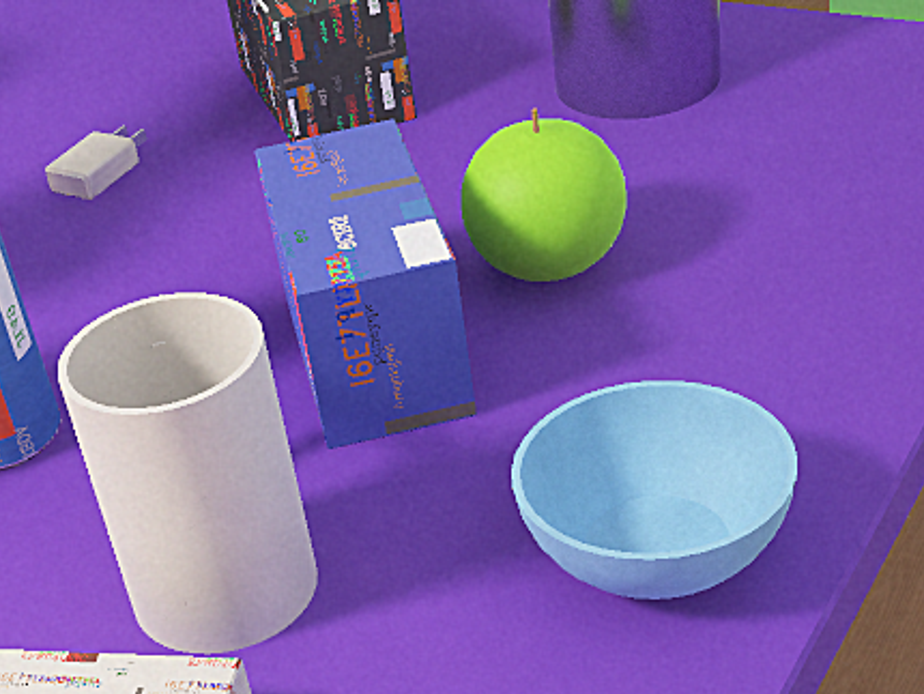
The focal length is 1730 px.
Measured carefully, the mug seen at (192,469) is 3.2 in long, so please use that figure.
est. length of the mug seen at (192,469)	3.2 in.
